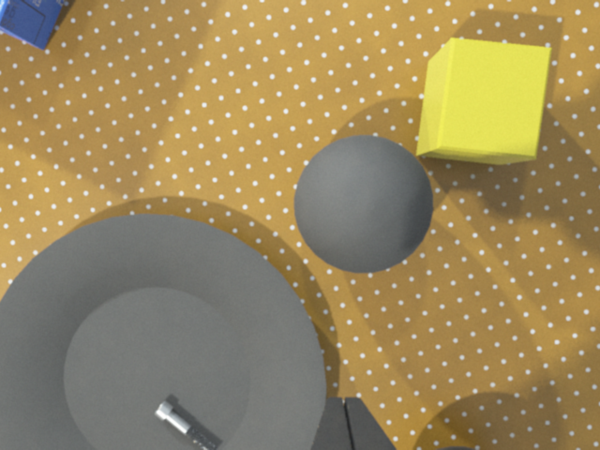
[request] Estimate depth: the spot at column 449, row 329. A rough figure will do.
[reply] That's 26 centimetres.
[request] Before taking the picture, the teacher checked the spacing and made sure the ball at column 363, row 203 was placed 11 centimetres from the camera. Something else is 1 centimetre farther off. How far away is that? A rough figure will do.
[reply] It works out to 12 centimetres.
